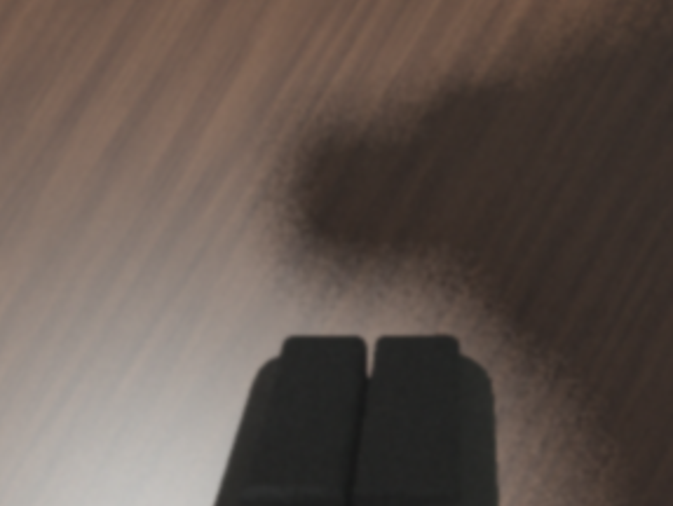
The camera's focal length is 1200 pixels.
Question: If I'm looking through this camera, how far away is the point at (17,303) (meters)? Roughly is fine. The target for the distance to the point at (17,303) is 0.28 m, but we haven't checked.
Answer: About 0.24 m from the camera.

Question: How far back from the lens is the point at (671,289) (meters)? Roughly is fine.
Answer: Estimated at 0.24 m.

